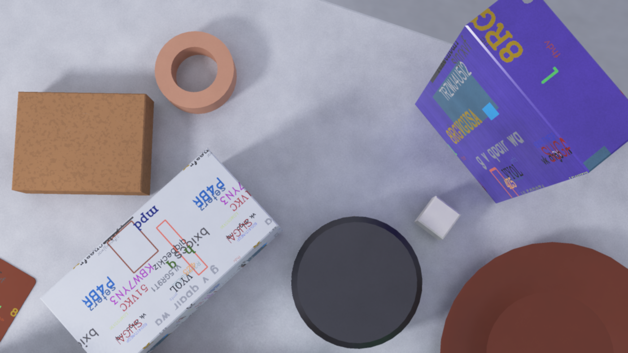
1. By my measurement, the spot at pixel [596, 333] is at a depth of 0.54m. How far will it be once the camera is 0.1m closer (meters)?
0.44m
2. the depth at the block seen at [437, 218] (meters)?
0.533m
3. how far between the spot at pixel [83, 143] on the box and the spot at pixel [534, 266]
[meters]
0.347m
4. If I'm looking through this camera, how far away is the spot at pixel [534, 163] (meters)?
0.427m
